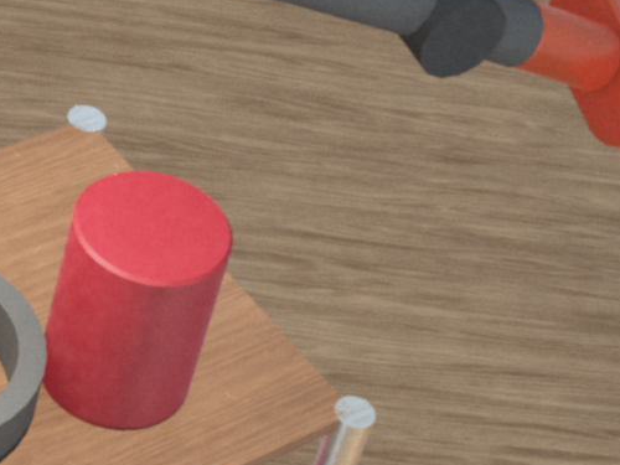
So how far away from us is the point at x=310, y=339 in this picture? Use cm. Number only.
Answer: 268.9
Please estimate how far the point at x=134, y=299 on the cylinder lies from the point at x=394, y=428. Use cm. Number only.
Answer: 182.9
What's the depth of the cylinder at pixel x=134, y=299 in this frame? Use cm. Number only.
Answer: 80.9
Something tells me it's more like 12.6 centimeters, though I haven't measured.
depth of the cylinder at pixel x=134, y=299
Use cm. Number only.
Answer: 80.9
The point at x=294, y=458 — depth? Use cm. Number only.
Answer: 255.5
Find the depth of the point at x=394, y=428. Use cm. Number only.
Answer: 262.2
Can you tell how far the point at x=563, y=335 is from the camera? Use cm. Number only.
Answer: 279.4
